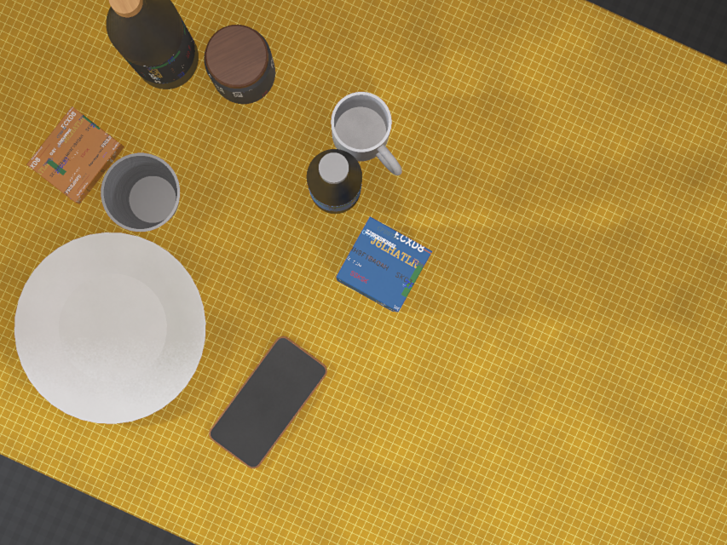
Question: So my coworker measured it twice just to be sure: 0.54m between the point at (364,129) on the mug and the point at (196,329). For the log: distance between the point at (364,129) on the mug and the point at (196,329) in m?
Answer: 0.54

